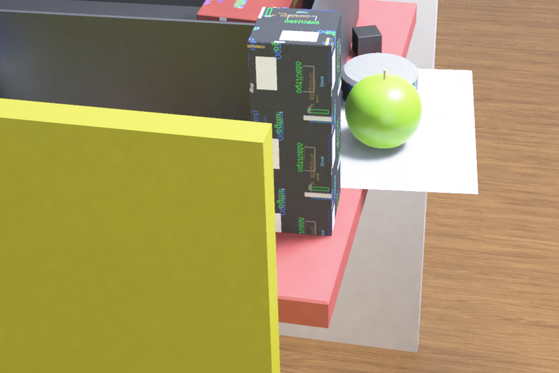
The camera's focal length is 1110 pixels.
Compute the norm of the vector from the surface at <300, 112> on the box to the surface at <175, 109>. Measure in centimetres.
16.1 centimetres
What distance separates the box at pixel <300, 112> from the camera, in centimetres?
93.8 centimetres
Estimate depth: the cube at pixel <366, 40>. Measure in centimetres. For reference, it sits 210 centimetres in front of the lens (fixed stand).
210 centimetres
